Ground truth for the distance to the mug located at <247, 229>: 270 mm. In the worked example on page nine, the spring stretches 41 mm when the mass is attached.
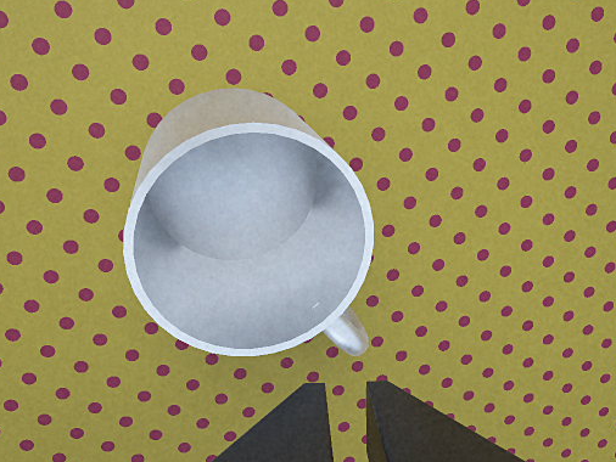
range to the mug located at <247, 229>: 270 mm
